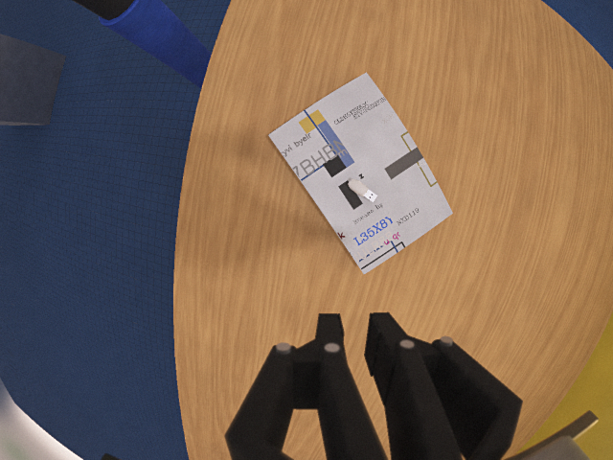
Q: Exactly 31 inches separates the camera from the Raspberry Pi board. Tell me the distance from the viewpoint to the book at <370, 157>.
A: 10 inches
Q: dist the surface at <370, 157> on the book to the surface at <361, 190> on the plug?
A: 1.4 inches
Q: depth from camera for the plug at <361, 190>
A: 9.9 inches
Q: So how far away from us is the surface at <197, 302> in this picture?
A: 12.9 inches
